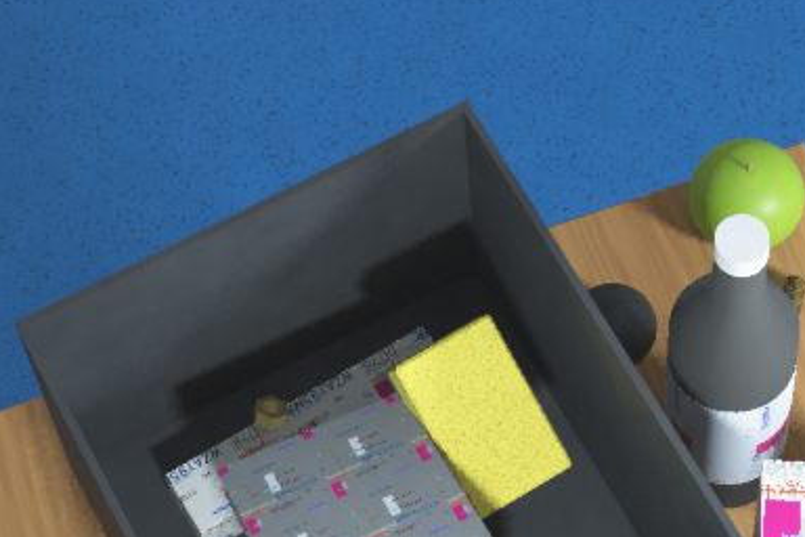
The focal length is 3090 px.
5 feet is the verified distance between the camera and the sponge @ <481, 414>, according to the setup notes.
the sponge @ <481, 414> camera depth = 5 feet
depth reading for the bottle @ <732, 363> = 5 feet
